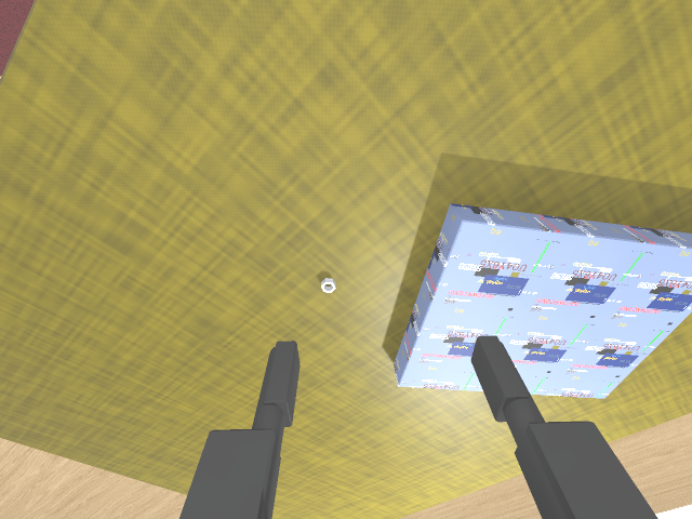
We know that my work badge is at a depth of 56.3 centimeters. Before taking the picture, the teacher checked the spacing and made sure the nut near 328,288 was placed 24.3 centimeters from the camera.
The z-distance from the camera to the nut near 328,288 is 24.3 centimeters.
